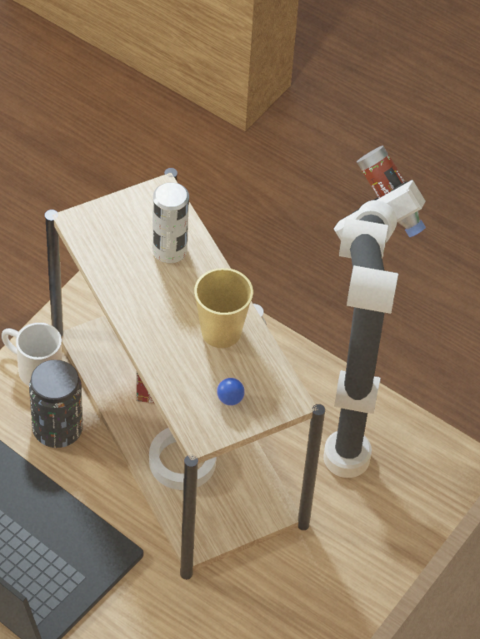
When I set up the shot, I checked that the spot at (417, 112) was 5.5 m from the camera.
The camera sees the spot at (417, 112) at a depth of 5.5 m.
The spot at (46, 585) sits 3.7 m from the camera.
